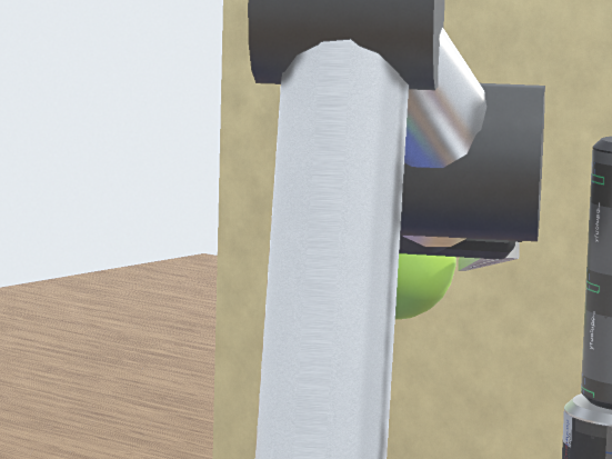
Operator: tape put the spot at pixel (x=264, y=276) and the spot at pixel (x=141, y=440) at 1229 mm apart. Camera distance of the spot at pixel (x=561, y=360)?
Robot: 3386 mm
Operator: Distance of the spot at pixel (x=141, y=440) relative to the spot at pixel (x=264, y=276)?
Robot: 1229 mm
